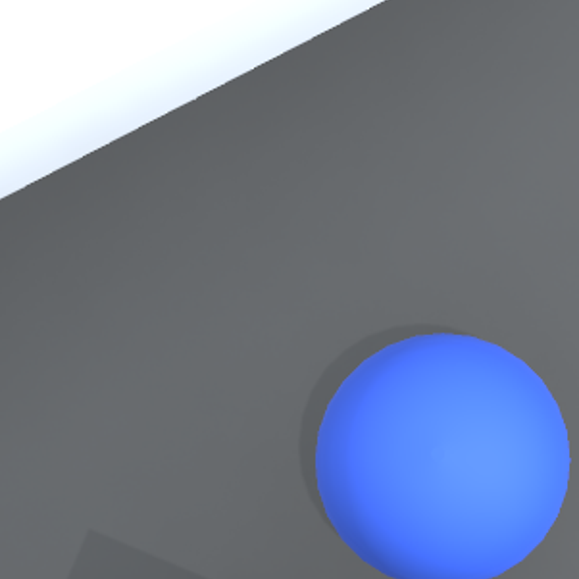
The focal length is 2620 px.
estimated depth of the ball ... 37 centimeters
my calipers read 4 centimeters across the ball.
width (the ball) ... 4 centimeters
